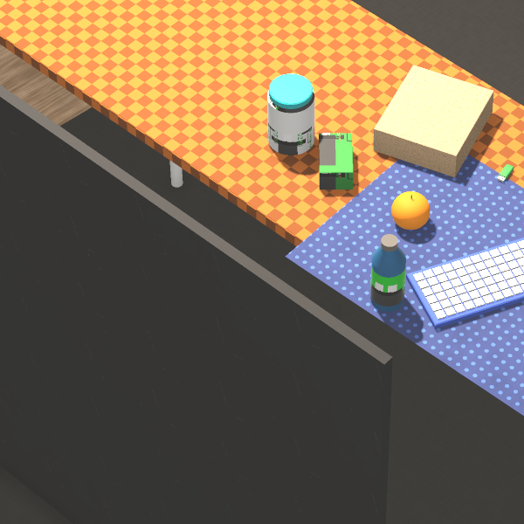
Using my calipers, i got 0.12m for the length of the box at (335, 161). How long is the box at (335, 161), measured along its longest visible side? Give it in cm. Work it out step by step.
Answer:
Physical size = 12.0 cm (given)
There's nothing to calculate: the length is 12.0 cm.
